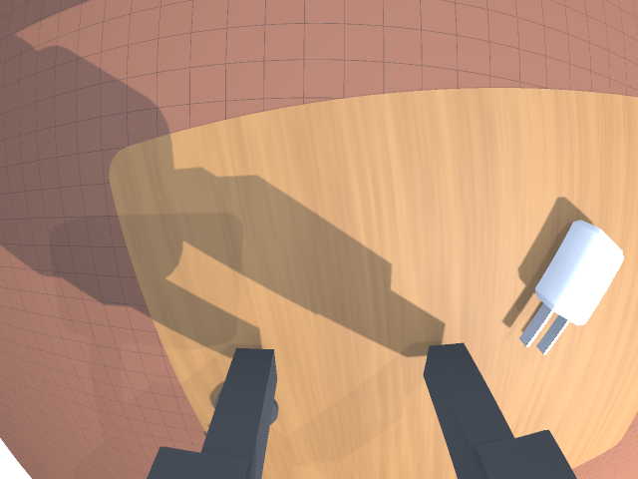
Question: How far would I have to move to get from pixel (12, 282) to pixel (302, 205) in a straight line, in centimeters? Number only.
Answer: 15.4

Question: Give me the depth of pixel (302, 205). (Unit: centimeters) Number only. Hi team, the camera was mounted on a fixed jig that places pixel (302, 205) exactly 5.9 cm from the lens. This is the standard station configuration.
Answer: 5.9

